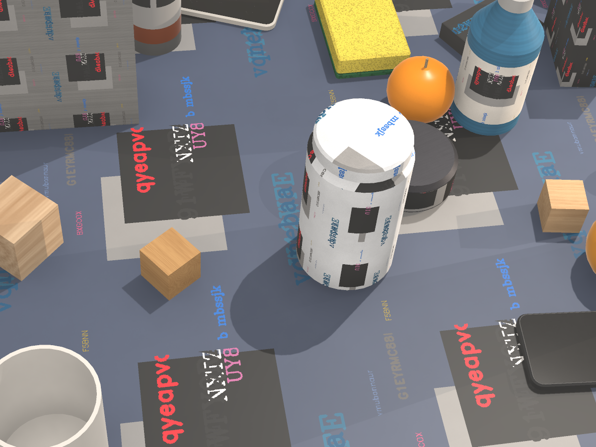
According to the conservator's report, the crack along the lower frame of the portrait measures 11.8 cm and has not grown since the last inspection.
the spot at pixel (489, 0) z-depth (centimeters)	116
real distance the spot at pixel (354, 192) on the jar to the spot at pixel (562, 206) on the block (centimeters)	22.8
